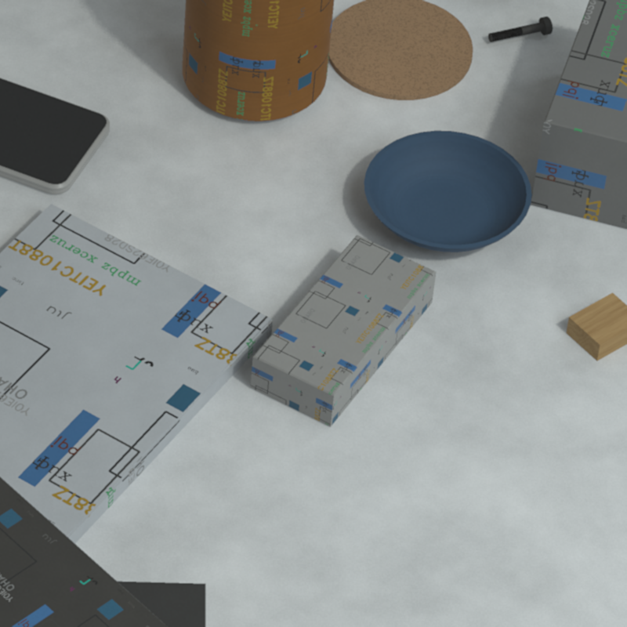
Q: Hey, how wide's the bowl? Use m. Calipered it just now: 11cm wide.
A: 0.11 meters
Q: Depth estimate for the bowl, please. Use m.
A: 2.38 meters
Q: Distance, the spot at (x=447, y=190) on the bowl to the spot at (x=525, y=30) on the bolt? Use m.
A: 0.17 meters
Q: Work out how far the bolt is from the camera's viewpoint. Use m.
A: 2.49 meters
